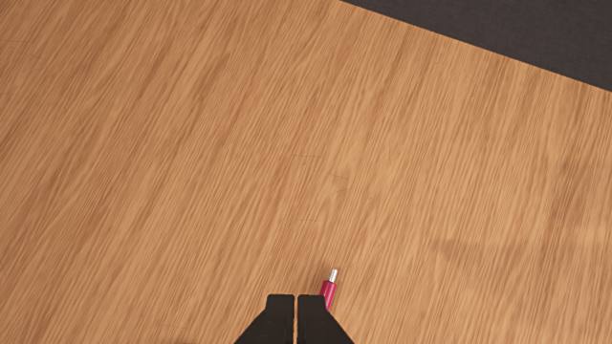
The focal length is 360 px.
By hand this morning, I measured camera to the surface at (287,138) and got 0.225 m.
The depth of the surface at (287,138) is 0.225 m.
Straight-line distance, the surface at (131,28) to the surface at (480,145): 0.244 m.
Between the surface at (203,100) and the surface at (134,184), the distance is 0.068 m.
